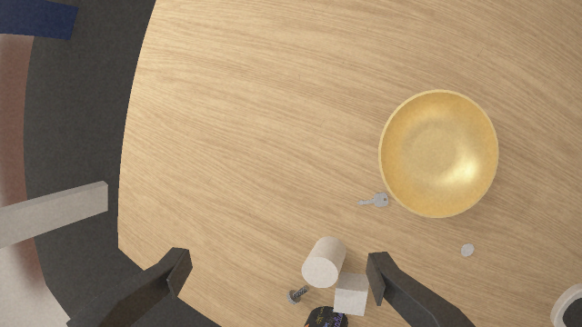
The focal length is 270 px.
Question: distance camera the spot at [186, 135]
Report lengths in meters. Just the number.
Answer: 0.42

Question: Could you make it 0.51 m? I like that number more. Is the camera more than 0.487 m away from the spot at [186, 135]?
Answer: no

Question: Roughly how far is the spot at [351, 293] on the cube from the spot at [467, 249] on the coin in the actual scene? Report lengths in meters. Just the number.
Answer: 0.172

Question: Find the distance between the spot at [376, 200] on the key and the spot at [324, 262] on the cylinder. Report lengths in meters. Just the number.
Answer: 0.104

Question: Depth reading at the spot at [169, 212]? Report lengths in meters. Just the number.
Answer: 0.464

